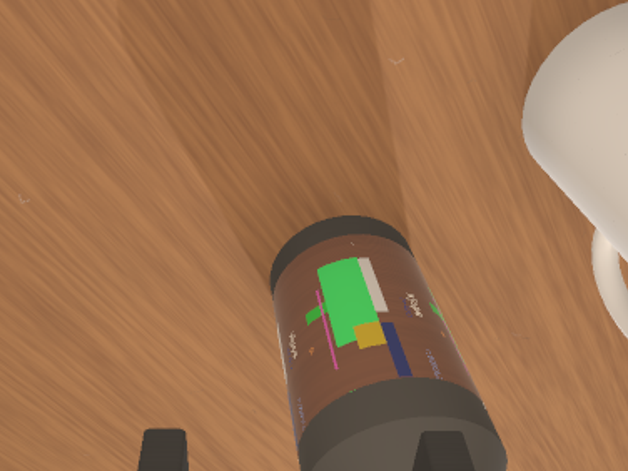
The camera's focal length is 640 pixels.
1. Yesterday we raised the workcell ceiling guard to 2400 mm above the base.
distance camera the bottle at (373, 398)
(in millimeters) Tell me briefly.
Around 208 mm.
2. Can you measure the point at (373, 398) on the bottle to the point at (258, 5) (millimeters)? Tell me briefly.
Somewhere around 142 mm.
